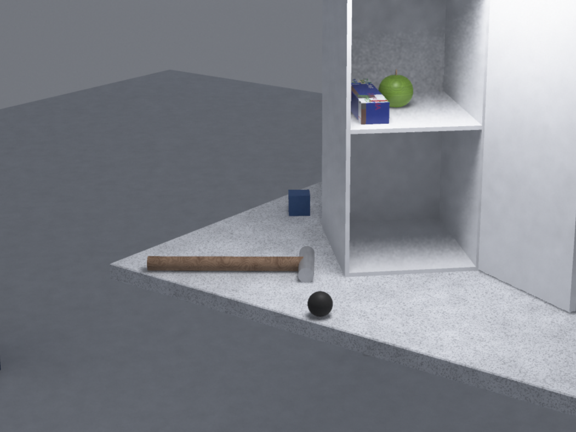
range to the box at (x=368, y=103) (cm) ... 203
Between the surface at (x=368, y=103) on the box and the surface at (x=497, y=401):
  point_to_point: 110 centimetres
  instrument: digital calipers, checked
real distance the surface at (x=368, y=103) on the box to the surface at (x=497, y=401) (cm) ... 110
